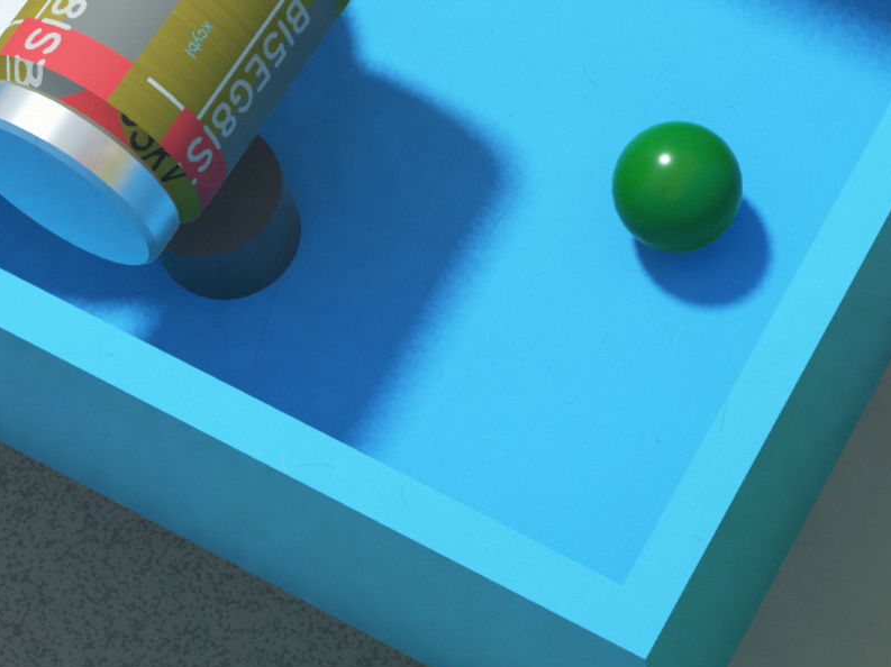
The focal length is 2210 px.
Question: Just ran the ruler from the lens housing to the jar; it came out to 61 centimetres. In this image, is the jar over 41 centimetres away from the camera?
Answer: Yes

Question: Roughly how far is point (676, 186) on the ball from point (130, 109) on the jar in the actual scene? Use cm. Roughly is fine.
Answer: Around 17 centimetres

